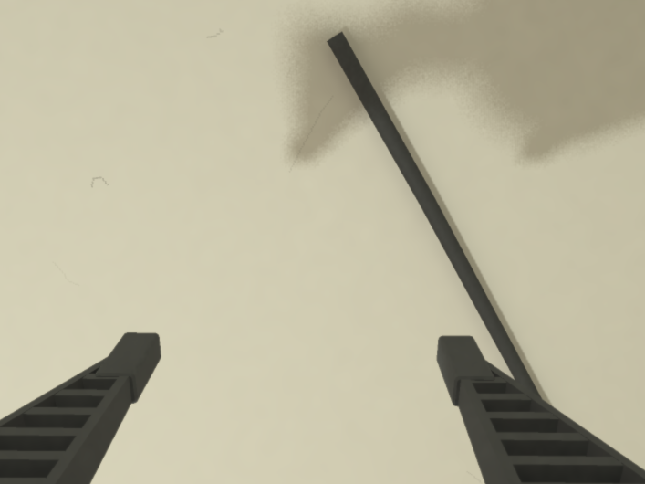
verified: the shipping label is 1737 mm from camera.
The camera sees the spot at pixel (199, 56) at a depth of 196 mm.
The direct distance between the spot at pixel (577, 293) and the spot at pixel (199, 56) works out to 178 mm.
